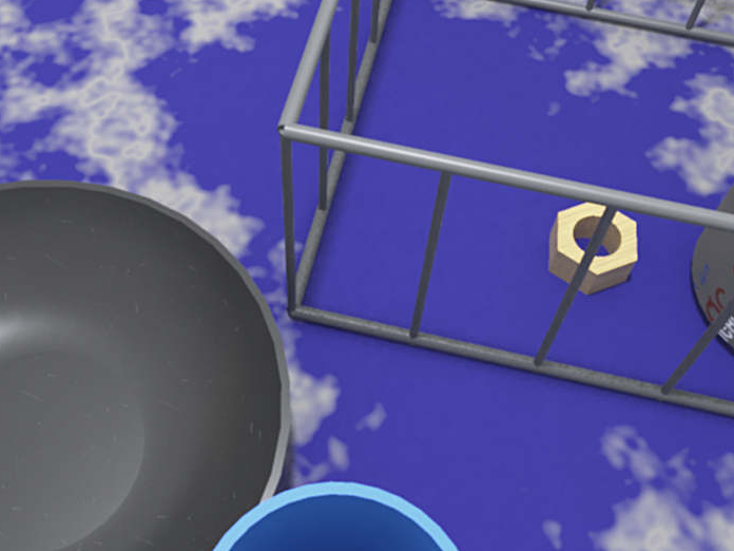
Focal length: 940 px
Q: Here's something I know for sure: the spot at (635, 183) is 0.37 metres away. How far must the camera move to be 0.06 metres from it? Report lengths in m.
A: That would be 0.31 metres.
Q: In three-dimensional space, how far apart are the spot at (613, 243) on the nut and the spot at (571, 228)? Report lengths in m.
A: Straight line: 0.02 metres.
